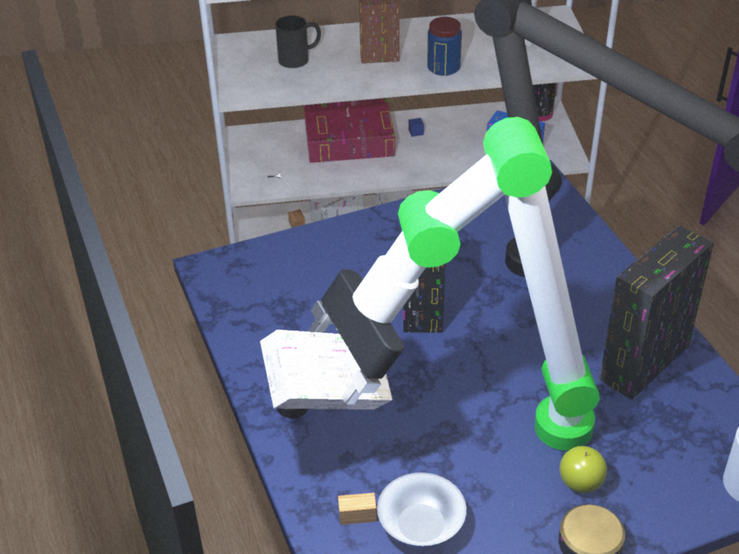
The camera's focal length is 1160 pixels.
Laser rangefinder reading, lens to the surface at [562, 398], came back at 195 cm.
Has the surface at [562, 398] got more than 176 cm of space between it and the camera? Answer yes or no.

Yes

